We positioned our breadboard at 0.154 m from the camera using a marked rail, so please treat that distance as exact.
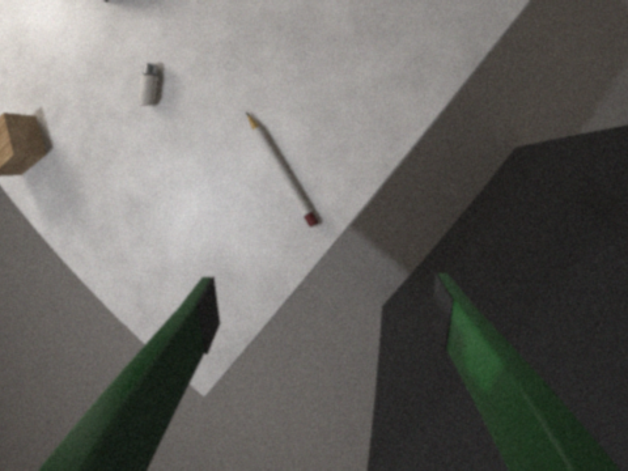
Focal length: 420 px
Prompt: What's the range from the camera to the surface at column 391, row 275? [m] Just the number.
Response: 1.323

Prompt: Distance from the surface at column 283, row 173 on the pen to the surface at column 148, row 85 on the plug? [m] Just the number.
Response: 0.174

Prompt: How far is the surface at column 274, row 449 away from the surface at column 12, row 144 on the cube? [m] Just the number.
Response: 1.466

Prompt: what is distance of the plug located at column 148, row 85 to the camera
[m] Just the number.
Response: 0.397

